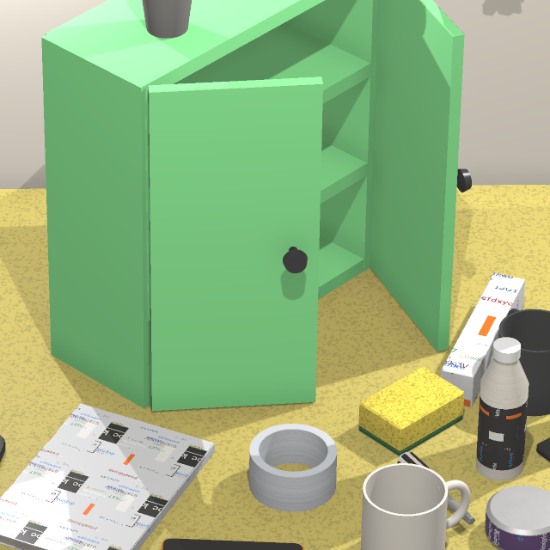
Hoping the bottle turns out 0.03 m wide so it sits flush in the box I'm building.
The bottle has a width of 0.05 m.
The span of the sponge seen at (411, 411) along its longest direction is 0.11 m.
